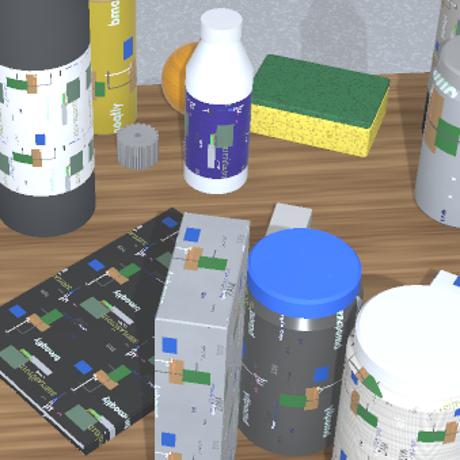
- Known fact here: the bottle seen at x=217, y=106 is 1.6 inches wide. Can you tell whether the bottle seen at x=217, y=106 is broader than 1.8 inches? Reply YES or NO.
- NO
